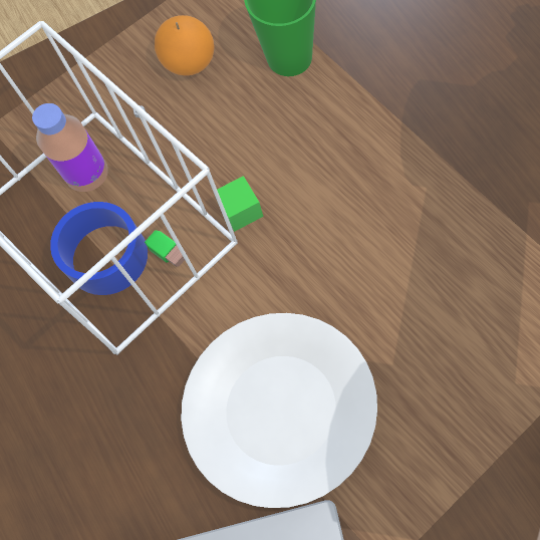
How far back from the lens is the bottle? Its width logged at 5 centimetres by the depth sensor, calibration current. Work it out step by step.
Physical span ≈ 5.0 cm (from the question)
Endpoints: (50, 160), (86, 133)
Span in pixels = √((86 - 50)² + (160 - 133)²) = 45 px
Focal length ≈ 810 px
Depth = focal length · physical span / span in pixels = 810 · 5.0 / 45 = 90.0 cm
